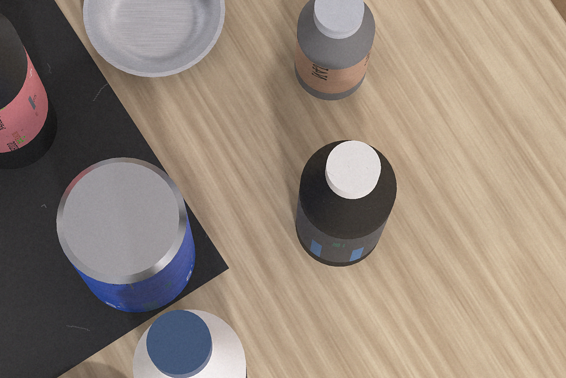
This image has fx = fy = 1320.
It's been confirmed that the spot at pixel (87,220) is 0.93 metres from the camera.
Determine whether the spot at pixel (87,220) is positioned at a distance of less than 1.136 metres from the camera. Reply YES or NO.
YES

